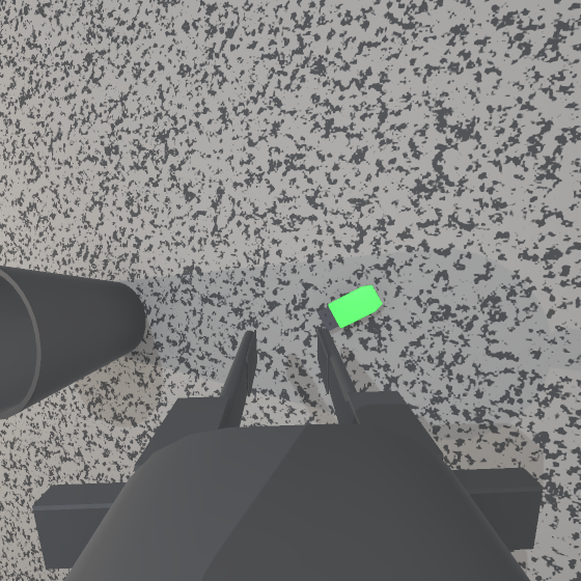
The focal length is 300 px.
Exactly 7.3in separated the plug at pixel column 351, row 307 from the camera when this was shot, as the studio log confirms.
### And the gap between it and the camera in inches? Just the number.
7.3

